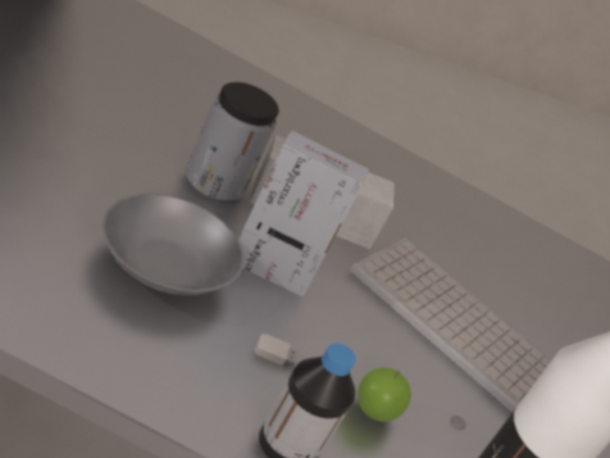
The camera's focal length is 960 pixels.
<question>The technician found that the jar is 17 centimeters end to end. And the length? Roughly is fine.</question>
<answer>17 centimeters</answer>
